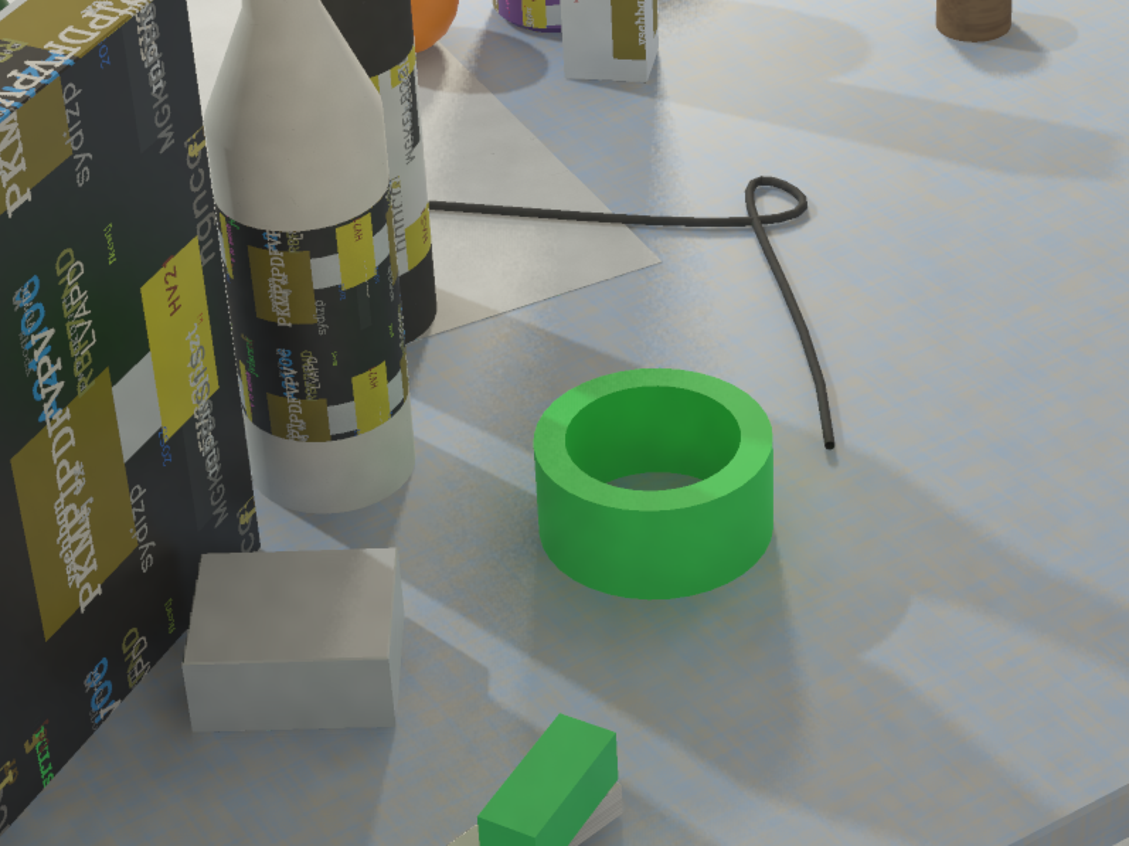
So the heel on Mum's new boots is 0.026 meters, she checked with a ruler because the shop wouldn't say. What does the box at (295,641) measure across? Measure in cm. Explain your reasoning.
Depth ≈ 115.9 cm
Edges: (185, 643), (400, 637)
Size in pixels = √((400 - 185)² + (643 - 637)²) = 215 px
Focal length ≈ 2860 px
Real size = depth · size in pixels / focal length = 115.9 · 215 / 2860 = 8.7 cm
